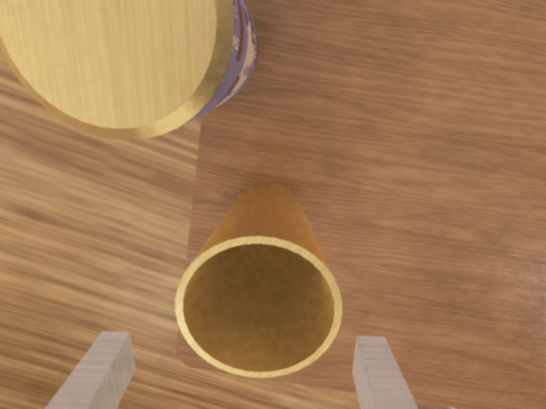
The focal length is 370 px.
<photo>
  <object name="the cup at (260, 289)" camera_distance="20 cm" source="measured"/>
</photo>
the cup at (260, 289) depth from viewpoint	20 cm
